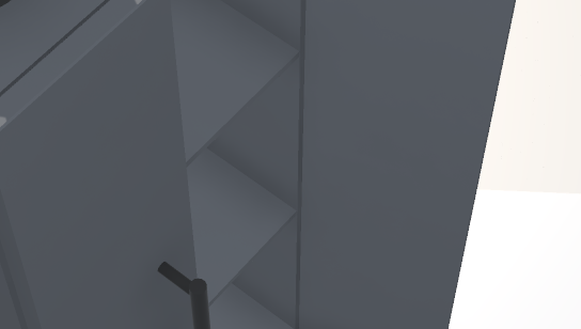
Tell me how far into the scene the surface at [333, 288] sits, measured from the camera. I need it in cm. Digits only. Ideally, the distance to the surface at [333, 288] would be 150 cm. 119.3
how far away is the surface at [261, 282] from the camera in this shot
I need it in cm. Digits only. 124.8
